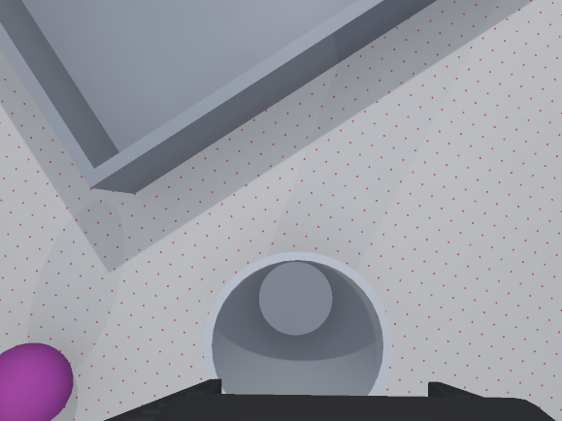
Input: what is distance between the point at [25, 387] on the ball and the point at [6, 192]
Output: Approximately 108 mm.
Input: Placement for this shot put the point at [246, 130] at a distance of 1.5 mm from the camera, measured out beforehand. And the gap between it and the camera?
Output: About 280 mm, going by the photo. Is 1.5 mm a typo?
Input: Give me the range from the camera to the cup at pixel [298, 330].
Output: Approximately 274 mm.
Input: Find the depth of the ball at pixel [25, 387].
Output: Approximately 241 mm.
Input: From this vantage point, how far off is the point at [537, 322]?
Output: Approximately 275 mm.
